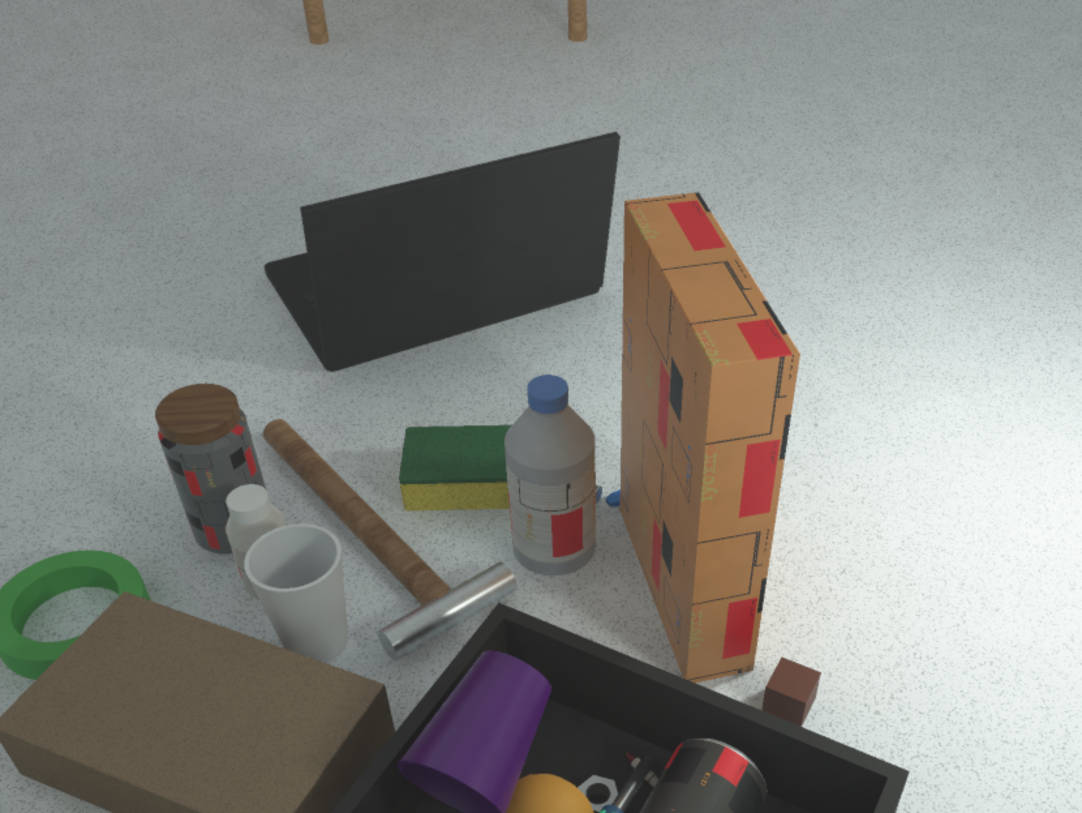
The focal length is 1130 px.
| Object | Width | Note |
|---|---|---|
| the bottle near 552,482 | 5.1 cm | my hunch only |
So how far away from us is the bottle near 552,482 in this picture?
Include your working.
Real span ≈ 6.6 cm
Edges: (507, 475), (595, 475)
Span in the image = 595 - 507 = 88 px
Distance from the camera = focal length * real span / span in the image = 1130 * 6.6 / 88 = 84.8 cm
